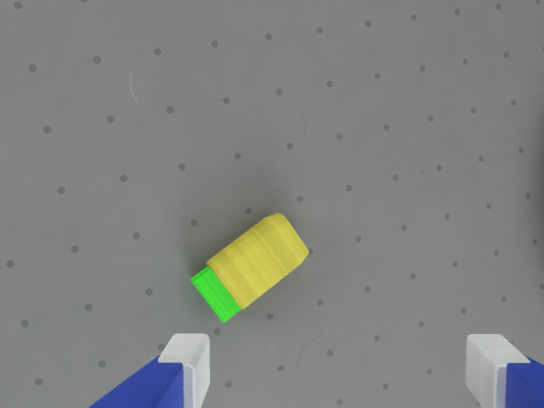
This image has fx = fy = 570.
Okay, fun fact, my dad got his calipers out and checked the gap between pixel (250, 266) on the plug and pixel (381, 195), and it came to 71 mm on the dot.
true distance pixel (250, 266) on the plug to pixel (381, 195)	71 mm
